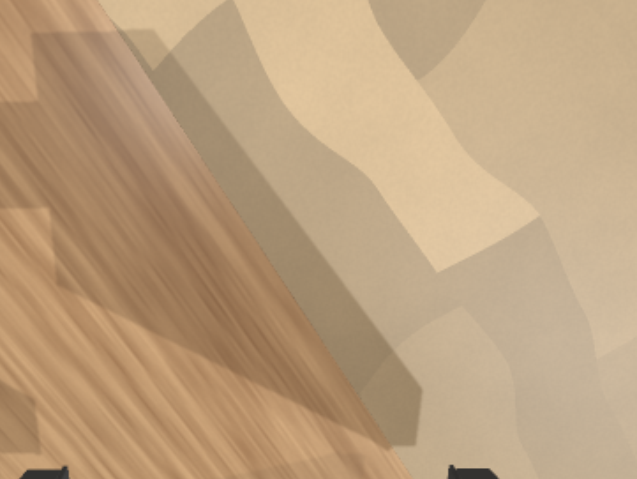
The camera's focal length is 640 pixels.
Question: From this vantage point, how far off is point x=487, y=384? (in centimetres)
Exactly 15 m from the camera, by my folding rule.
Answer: Roughly 14.9 centimeters. The 15 m figure must have the wrong number or unit.

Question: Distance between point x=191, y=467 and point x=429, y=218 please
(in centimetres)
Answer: 8 centimeters

